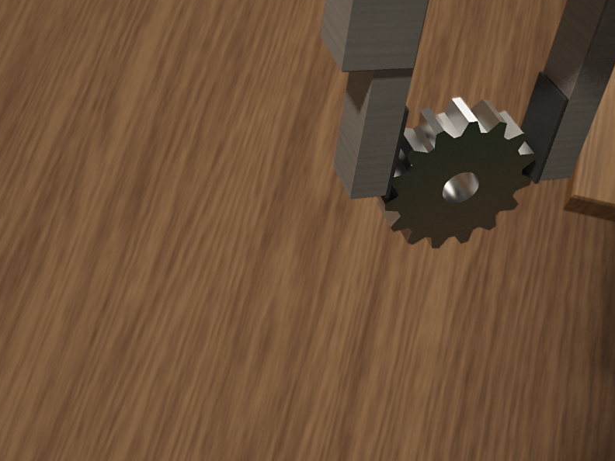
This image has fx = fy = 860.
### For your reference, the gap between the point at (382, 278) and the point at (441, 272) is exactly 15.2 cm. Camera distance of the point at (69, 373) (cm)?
209.4

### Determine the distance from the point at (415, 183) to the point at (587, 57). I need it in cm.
9.3

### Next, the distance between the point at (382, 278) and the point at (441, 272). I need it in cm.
15.2

